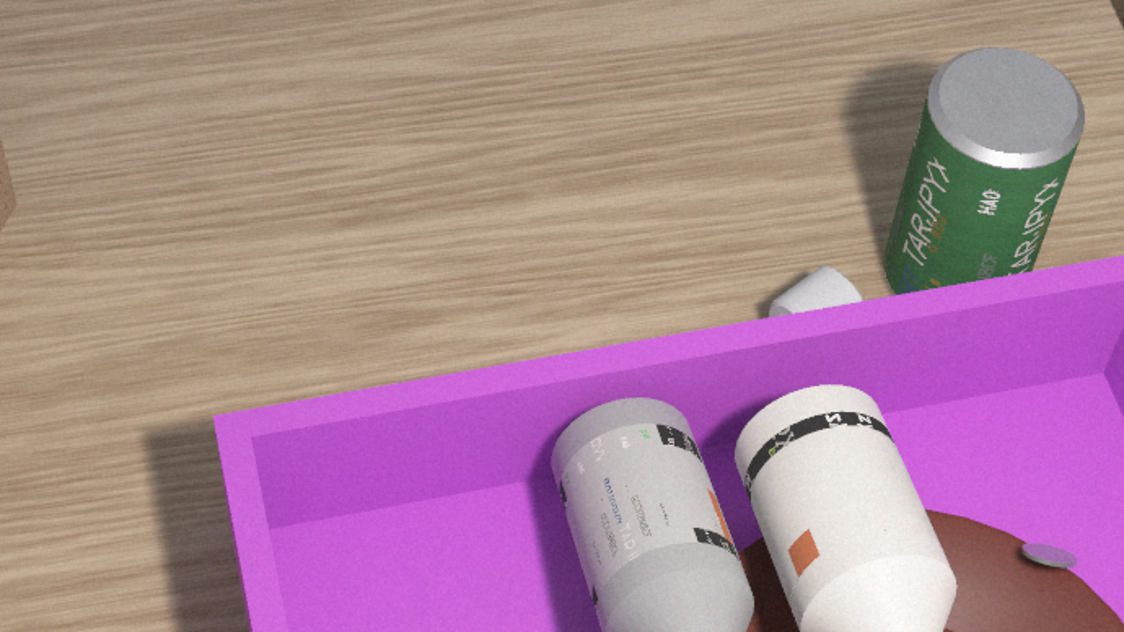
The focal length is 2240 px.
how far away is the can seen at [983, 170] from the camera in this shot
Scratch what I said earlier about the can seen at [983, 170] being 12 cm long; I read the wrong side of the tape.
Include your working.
Actual size ≈ 10.5 cm
Edge pixels: (958, 284), (1021, 51)
Size in pixels = √((1021 - 958)² + (284 - 51)²) = 241 px
Depth = focal length × actual size / size in pixels = 2240 × 10.5 / 241 = 97.6 cm
